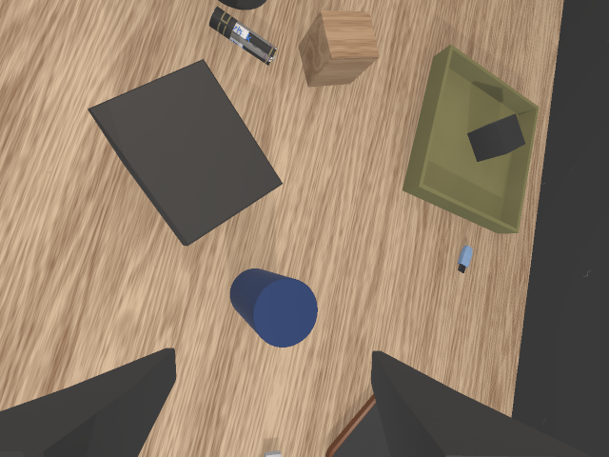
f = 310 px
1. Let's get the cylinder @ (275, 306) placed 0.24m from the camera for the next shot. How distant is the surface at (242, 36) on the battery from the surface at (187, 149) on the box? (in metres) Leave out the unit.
0.141
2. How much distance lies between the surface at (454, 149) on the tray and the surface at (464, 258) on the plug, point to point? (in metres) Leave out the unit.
0.112
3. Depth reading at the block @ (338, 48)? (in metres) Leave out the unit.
0.223
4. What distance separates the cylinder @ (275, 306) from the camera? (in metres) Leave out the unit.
0.165
